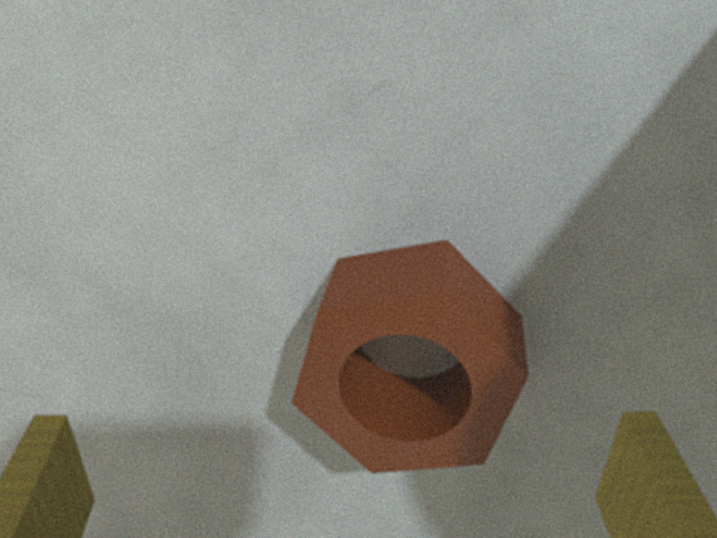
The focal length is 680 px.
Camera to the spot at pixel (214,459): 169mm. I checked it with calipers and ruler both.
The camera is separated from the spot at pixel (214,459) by 169mm.
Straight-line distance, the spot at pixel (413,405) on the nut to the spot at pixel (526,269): 36mm.
